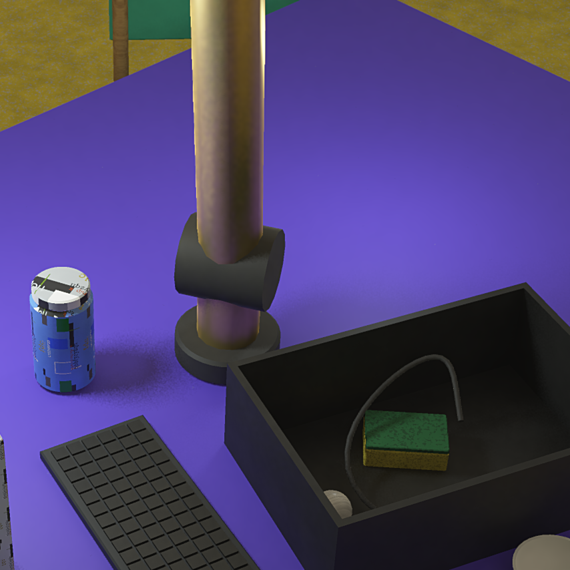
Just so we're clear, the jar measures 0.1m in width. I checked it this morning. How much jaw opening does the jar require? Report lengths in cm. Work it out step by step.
Physical span ≈ 10.0 cm (given)
Answer: 10.0 cm
